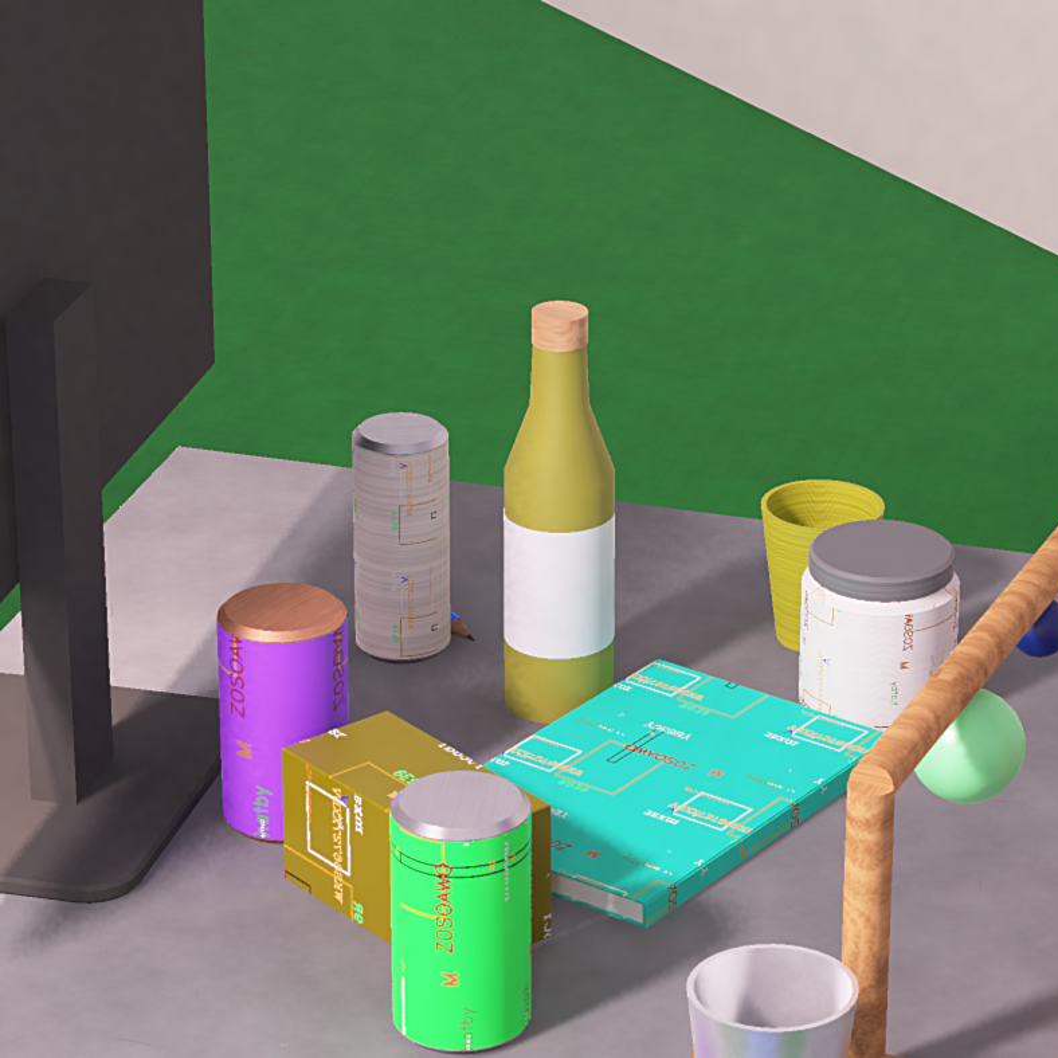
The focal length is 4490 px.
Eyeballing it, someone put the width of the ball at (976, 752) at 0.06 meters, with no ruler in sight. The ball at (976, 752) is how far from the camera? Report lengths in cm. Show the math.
Actual size ≈ 5.3 cm
Endpoints: (944, 798), (1014, 713)
Size in the image = √((1014 − 944)² + (798 − 713)²) = 110 px
Depth = focal length × actual size ÷ size in the image = 4490 × 5.3 ÷ 110 = 216.3 cm
